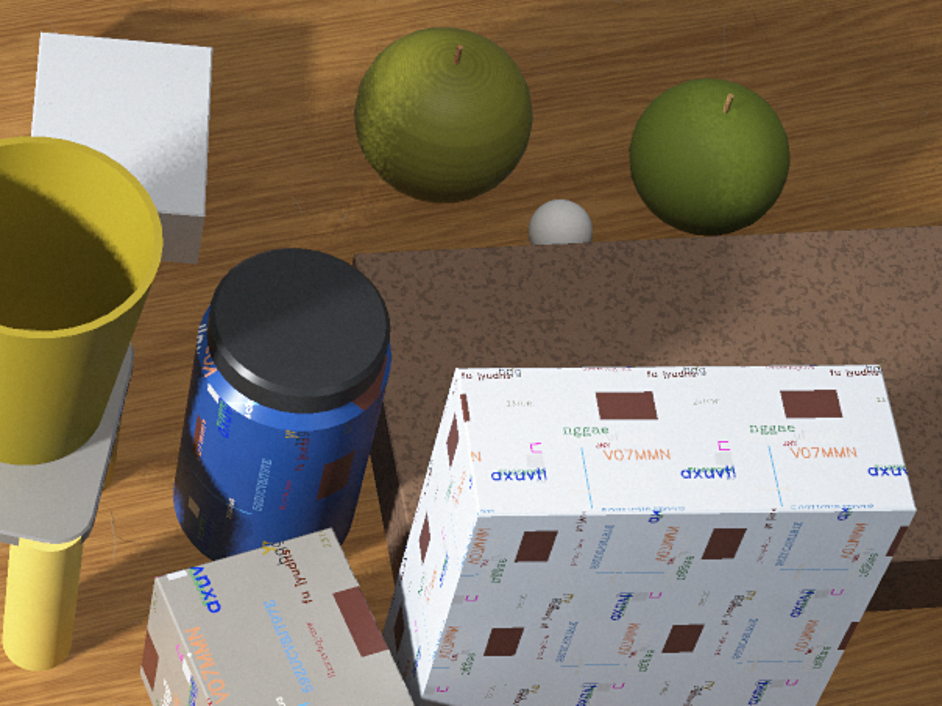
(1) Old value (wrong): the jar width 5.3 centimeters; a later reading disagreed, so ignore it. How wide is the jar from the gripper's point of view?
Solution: In reality, the jar is 7 centimeters wide.
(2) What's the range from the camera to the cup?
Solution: The cup has a depth from the camera of 115 centimeters.
